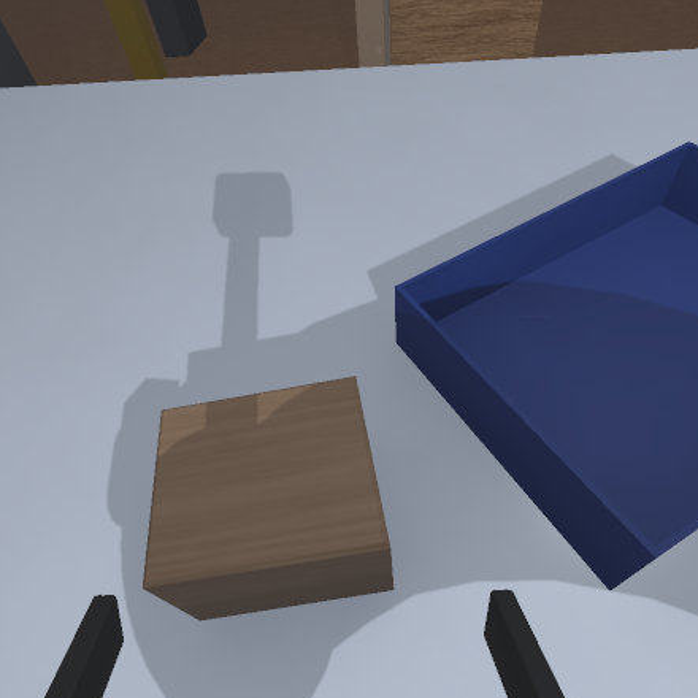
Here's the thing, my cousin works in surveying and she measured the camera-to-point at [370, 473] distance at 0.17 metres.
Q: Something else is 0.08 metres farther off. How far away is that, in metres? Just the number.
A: 0.25
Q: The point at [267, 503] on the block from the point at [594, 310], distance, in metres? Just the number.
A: 0.21
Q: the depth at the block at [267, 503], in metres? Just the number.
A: 0.17
